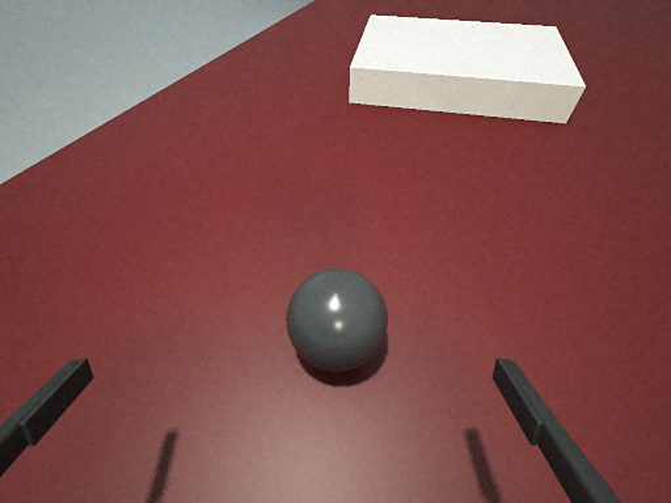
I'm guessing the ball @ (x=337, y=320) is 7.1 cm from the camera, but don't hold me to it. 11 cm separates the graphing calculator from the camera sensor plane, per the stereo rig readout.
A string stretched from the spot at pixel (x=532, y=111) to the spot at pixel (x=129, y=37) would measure 240.9 cm.
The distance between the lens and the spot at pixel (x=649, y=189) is 21.8 cm.
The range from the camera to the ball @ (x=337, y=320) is 12.1 cm.
